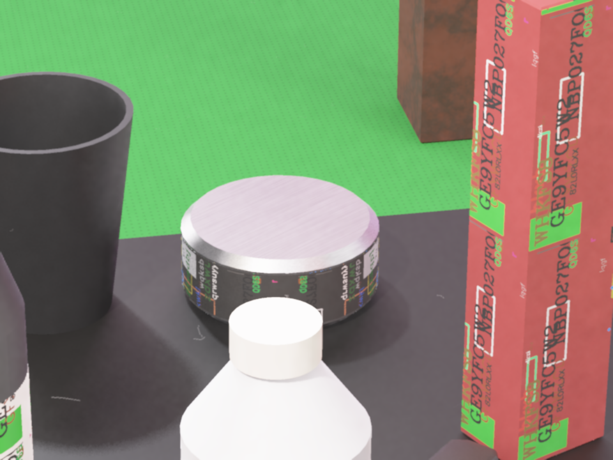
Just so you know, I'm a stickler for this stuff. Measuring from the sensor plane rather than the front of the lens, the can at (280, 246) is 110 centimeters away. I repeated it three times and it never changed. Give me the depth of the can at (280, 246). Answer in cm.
110 centimeters
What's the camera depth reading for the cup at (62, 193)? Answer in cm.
~106 centimeters
